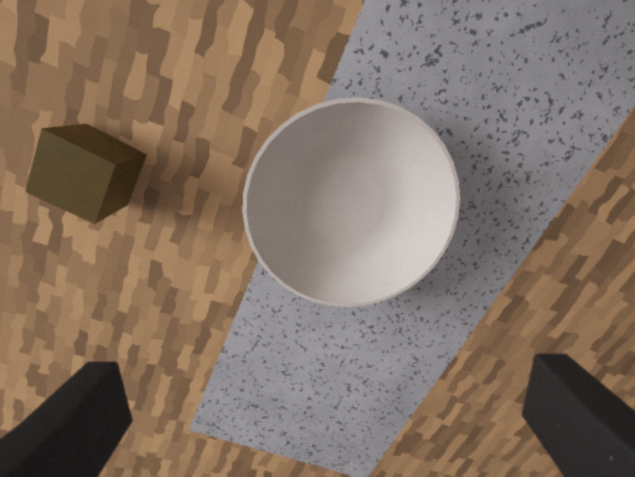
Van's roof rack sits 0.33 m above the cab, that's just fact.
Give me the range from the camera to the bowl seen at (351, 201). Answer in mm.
304mm
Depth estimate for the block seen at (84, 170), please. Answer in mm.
245mm
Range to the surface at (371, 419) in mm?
408mm
